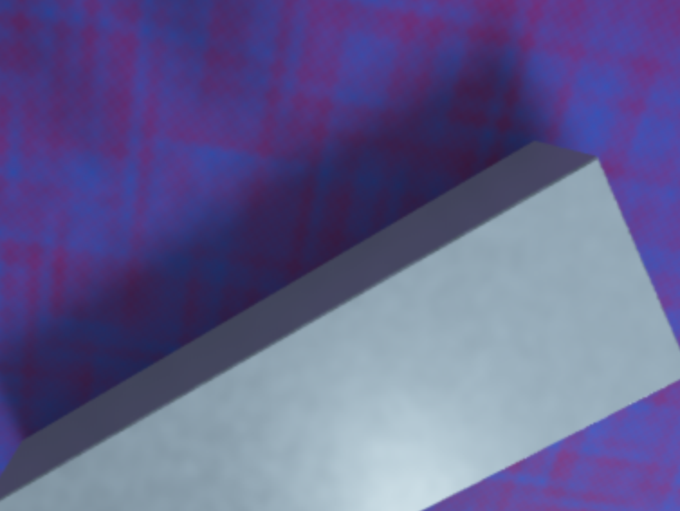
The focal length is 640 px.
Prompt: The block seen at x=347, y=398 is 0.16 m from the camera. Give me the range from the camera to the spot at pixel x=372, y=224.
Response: 0.184 m

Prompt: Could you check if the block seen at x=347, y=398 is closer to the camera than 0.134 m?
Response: No

